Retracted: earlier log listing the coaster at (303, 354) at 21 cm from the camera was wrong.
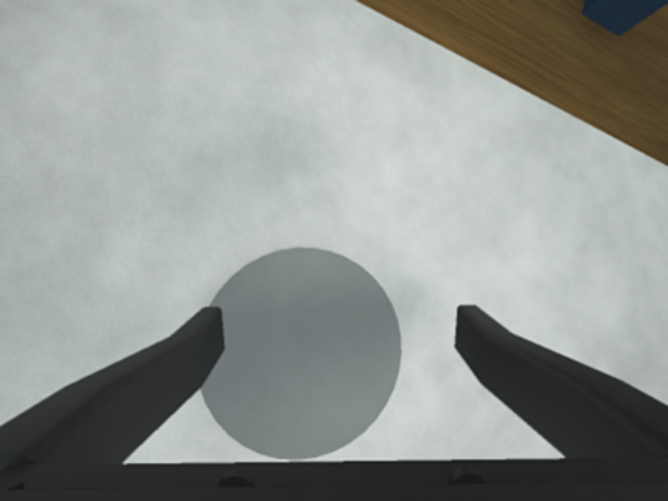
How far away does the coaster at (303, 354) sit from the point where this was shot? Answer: 16.8 cm
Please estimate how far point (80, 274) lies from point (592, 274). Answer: 27.4 cm
